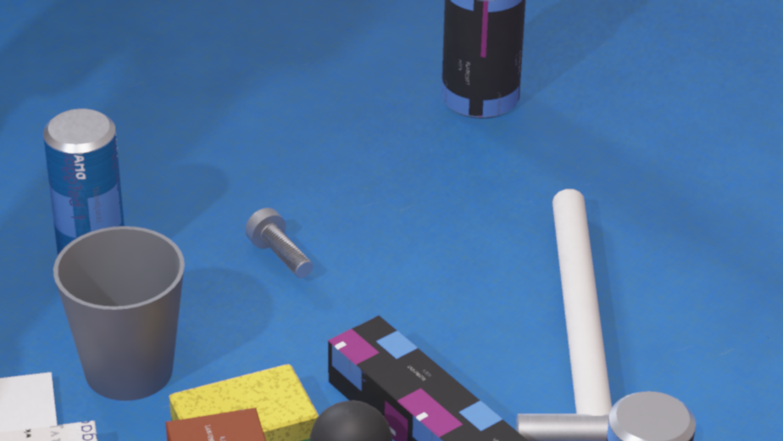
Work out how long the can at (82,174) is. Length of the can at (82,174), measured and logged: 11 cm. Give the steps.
True span = 11.0 cm, as given
No estimate is needed, so the answer is 11.0 cm.
